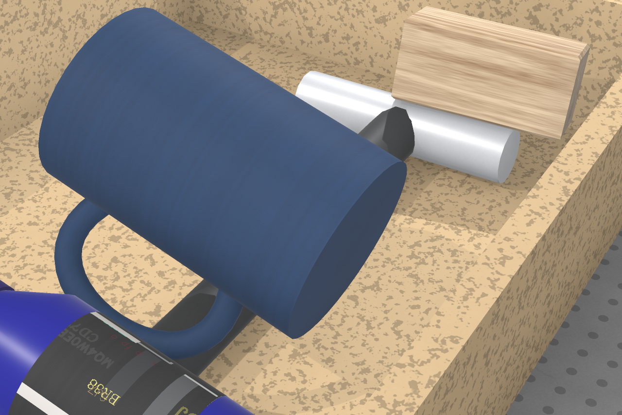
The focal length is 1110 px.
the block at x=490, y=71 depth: 0.509 m
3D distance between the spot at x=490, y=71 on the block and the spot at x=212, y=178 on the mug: 0.198 m
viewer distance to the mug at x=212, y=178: 0.356 m
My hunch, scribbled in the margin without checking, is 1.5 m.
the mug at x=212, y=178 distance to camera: 0.356 m
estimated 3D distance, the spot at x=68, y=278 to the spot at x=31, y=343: 0.059 m
